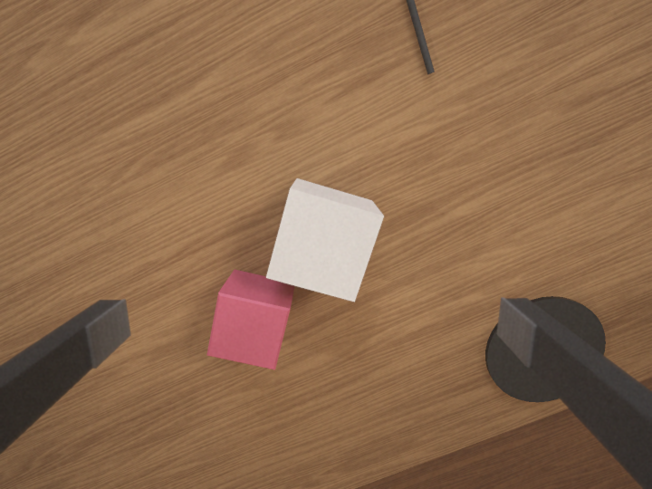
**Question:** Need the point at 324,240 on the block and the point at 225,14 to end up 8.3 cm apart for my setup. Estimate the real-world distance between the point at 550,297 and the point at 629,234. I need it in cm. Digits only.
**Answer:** 6.9

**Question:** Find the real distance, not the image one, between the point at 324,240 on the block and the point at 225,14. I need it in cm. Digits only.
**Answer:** 15.1

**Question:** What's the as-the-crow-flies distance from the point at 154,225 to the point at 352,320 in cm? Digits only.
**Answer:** 15.9

